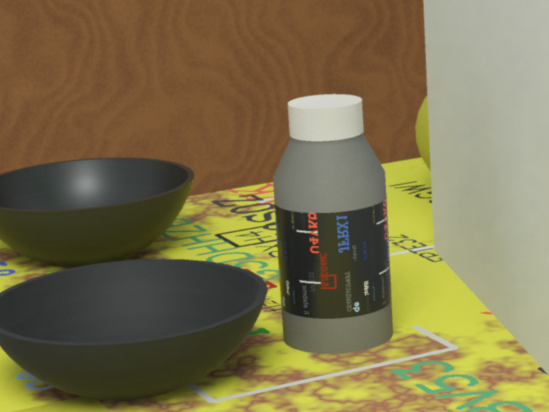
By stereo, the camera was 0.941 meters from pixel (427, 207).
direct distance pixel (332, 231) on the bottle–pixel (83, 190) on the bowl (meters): 0.259
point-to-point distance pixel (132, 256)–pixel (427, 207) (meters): 0.163
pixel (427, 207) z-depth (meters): 0.941
